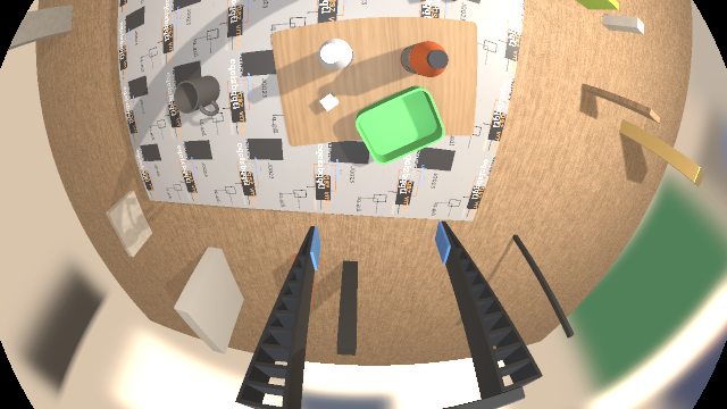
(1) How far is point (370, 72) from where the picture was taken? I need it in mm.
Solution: 452 mm.
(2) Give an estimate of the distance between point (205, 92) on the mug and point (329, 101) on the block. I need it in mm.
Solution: 278 mm.
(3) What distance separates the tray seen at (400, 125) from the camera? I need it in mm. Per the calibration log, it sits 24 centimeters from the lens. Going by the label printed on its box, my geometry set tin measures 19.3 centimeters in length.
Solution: 240 mm.
